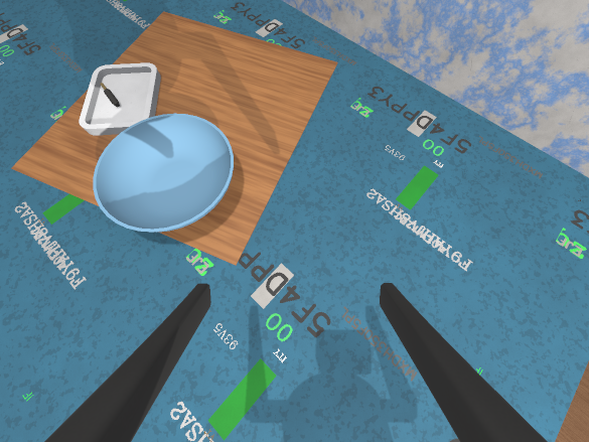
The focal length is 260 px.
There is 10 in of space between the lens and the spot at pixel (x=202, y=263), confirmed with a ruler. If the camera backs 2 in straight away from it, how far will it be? 12 in
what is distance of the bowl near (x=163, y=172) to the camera 11.2 in
